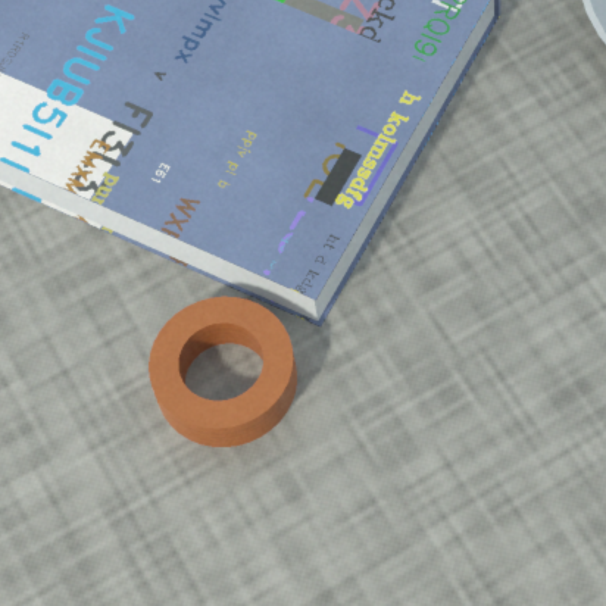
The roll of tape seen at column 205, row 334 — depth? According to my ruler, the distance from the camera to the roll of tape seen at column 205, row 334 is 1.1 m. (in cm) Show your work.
Depth = 110.0 cm, as given
So the depth is 110.0 cm.
